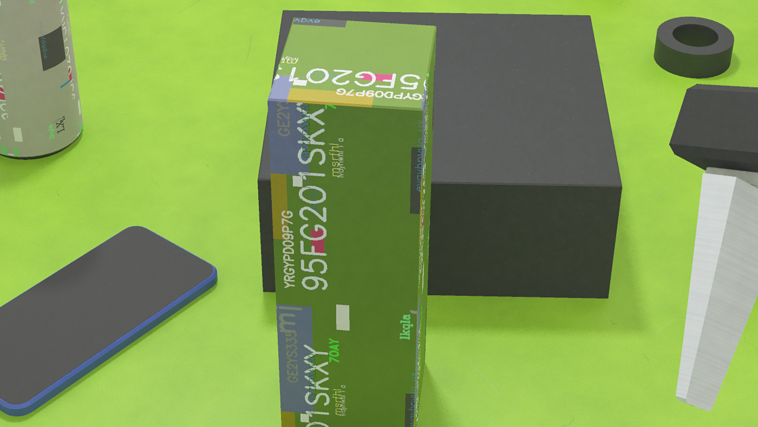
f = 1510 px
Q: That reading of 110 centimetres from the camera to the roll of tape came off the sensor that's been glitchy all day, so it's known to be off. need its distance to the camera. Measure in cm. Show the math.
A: True size ≈ 5.2 cm
Opposite edges: (655, 42), (731, 52)
Size in the image = √((731 - 655)² + (52 - 42)²) = 77 px
Distance from the camera = focal length × true size / size in the image = 1510 × 5.2 / 77 = 102.0 cm
